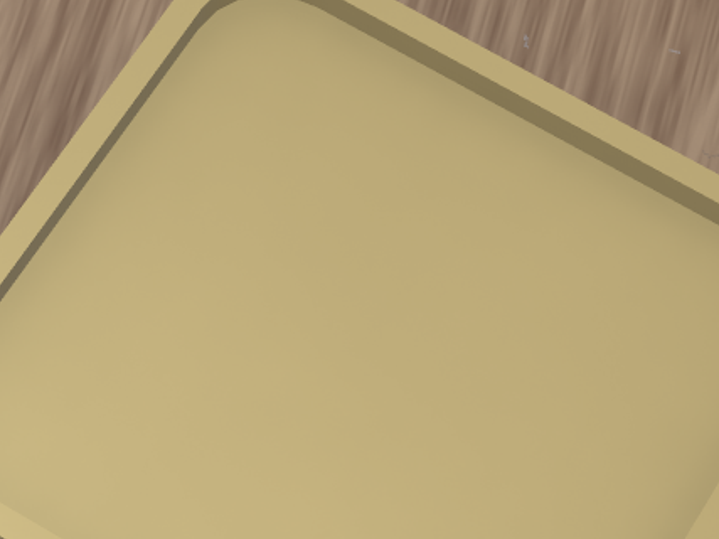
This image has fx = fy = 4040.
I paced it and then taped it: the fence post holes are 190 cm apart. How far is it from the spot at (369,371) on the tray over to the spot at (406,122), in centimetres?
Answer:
About 7.1 cm.
